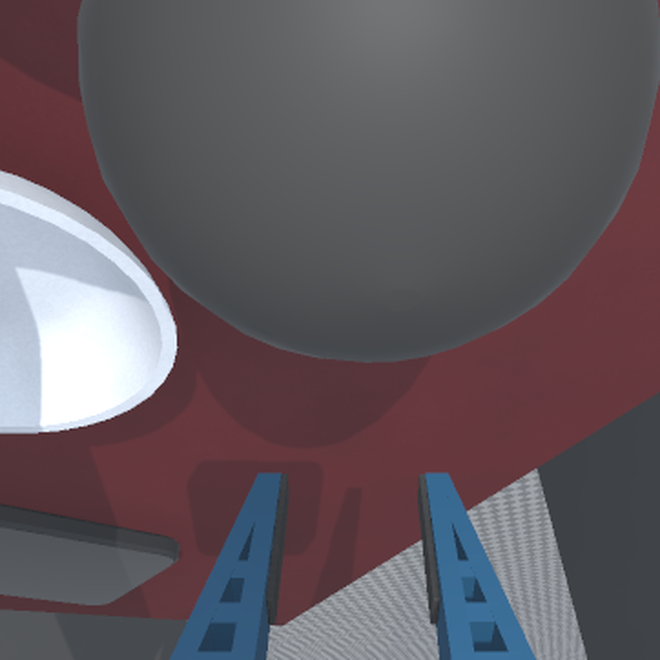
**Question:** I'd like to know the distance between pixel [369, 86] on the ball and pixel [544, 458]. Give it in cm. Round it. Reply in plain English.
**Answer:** A string stretched from pixel [369, 86] on the ball to pixel [544, 458] would measure 22 centimetres.

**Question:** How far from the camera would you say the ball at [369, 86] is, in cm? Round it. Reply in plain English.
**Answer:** The camera sees the ball at [369, 86] at a depth of 6 centimetres.

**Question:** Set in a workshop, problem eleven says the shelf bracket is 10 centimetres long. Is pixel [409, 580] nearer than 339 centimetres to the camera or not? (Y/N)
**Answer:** Y.

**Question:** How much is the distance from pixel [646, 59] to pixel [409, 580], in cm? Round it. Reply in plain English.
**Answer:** In the real scene, pixel [646, 59] and pixel [409, 580] are separated by 262 centimetres, point to point.

